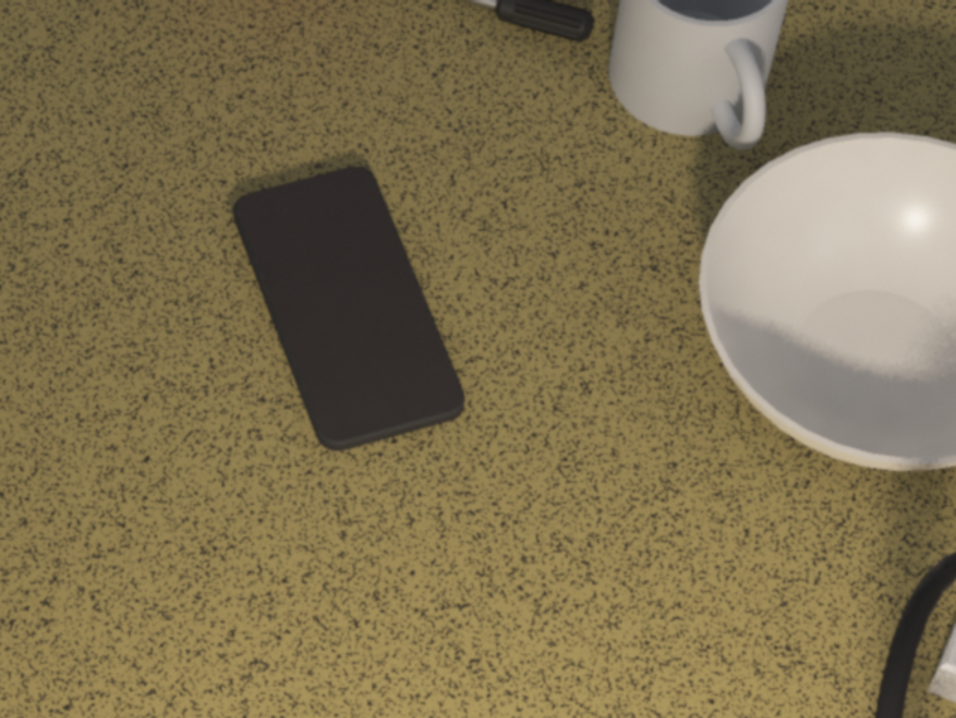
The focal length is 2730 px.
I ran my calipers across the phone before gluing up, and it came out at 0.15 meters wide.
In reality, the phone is 0.15 meters wide.
